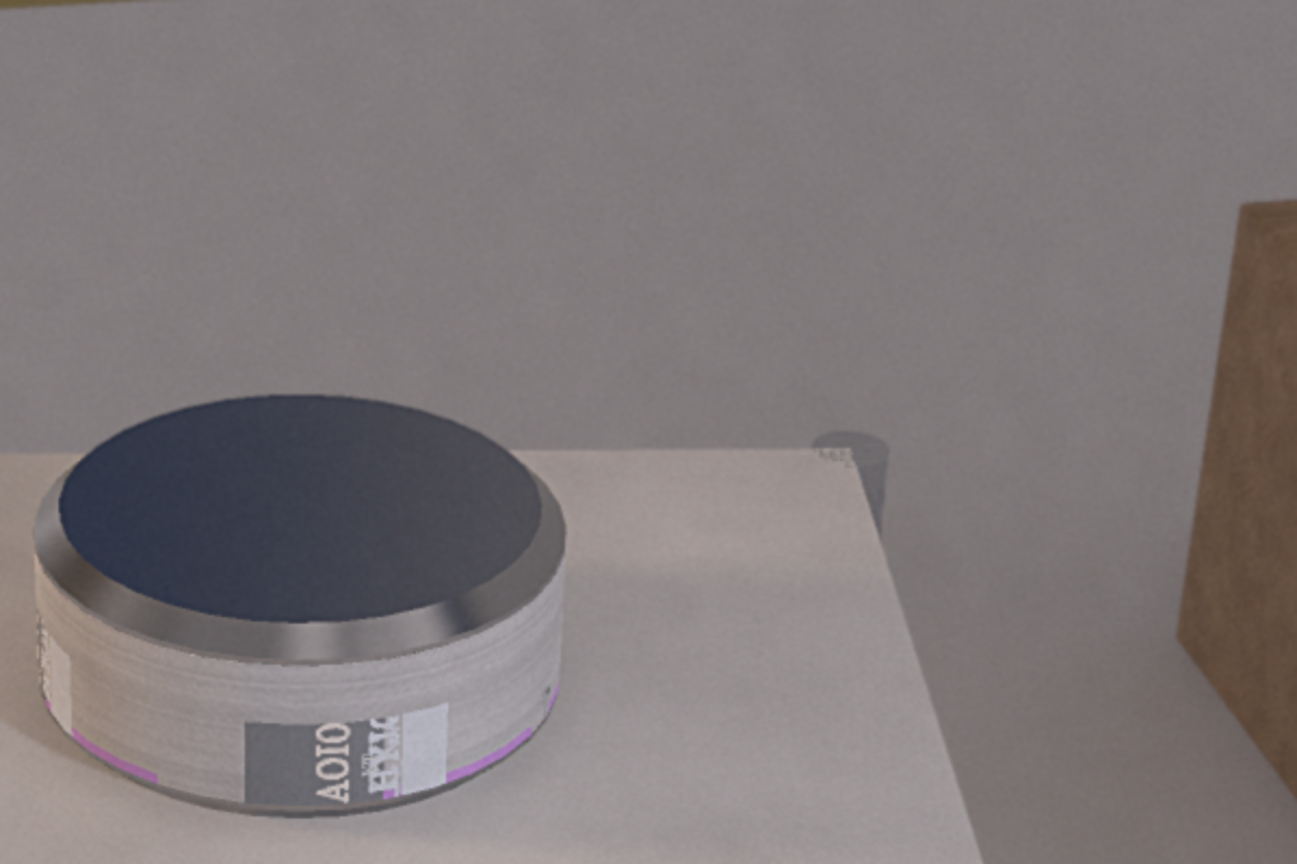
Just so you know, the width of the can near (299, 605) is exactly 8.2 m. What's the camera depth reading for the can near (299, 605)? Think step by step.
8.2 m can't be right, so I'll go by the picture.
Real span: about 8.2 cm
Edge pixels: (37, 606), (561, 606)
Apparent span = 561 - 37 = 524 px
Focal length: about 3680 px
Distance = focal length * real span / apparent span = 3680 * 8.2 / 524 = 57.6 cm
